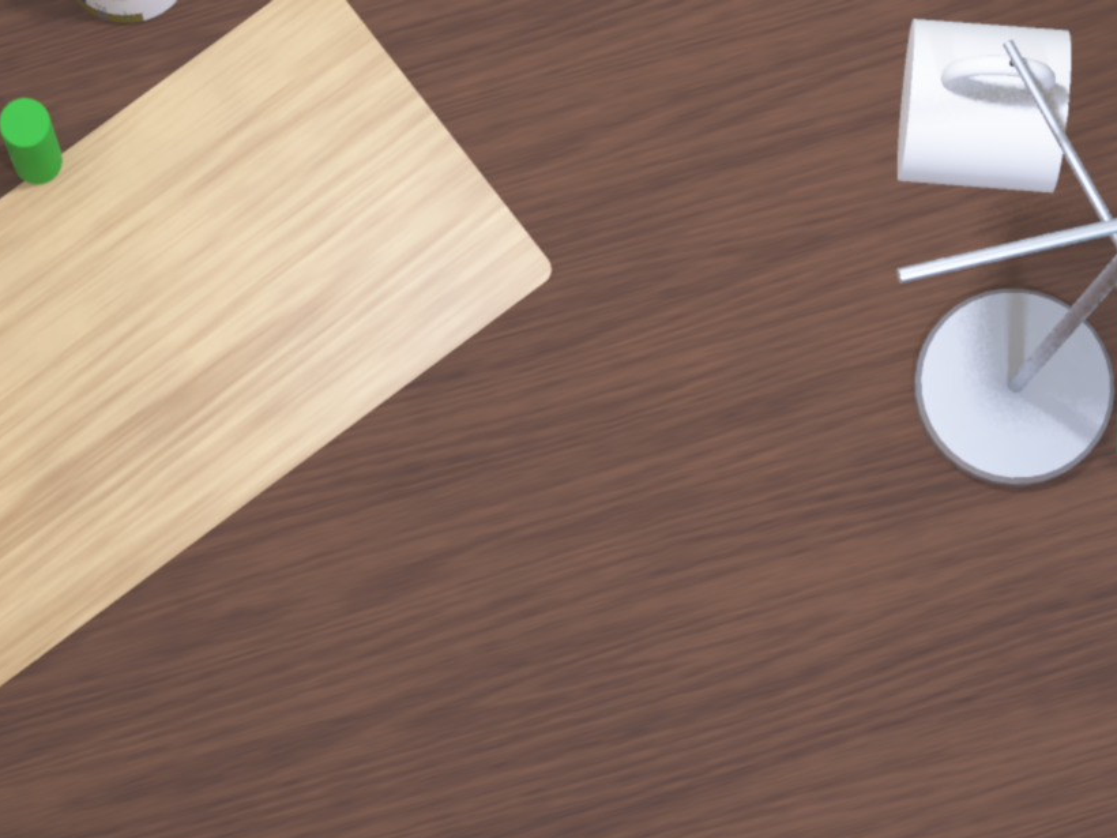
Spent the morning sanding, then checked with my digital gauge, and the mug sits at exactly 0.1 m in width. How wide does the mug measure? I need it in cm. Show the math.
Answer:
Real span = 10.0 cm (given)
No estimate is needed, so the answer is 10.0 cm.
